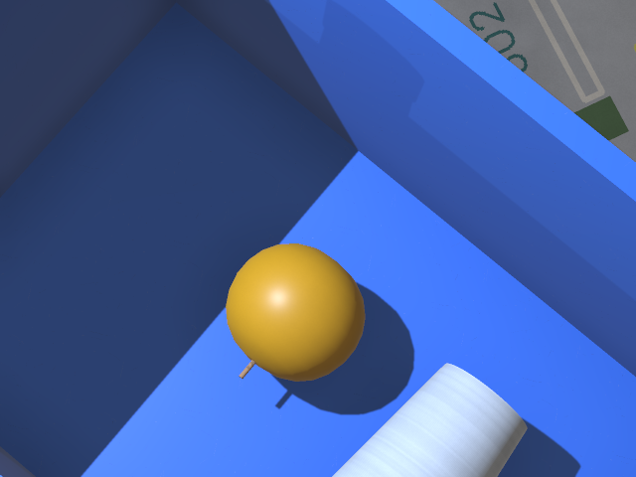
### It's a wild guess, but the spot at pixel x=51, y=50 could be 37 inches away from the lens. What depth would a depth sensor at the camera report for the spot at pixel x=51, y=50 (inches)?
28.7 inches

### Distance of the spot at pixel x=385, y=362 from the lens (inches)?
32.5 inches

